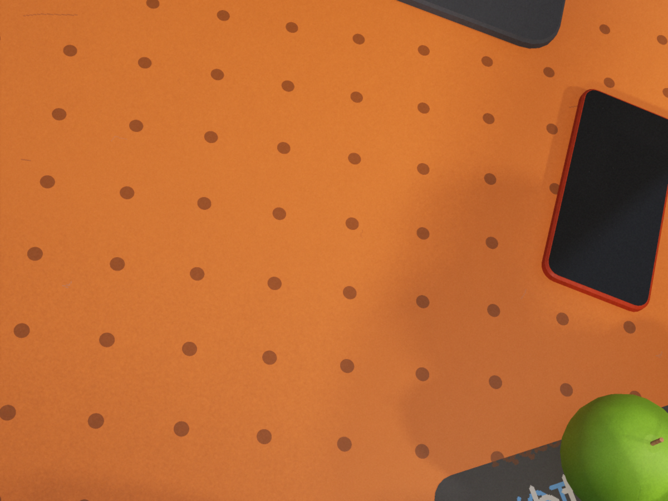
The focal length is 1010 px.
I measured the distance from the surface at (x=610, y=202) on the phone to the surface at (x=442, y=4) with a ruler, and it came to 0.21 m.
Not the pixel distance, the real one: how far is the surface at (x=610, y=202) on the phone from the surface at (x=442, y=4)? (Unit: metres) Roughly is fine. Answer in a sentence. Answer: The surface at (x=610, y=202) on the phone and the surface at (x=442, y=4) are 0.21 m apart.
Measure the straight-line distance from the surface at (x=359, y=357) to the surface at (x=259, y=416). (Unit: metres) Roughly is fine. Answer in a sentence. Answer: Going straight from the surface at (x=359, y=357) to the surface at (x=259, y=416) covers 0.08 m.
